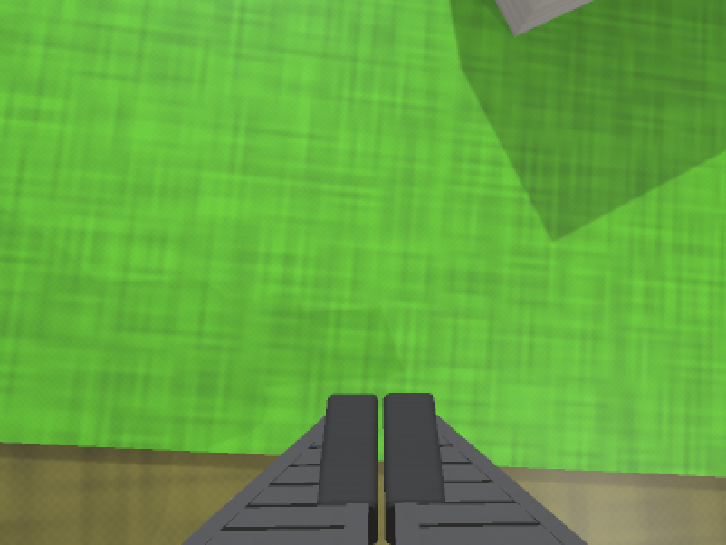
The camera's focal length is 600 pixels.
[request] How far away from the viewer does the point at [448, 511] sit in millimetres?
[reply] 79
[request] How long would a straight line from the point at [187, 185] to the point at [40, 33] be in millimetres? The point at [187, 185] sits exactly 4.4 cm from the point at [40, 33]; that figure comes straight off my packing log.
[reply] 44
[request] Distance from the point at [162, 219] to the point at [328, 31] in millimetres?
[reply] 55
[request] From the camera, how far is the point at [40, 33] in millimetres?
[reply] 127
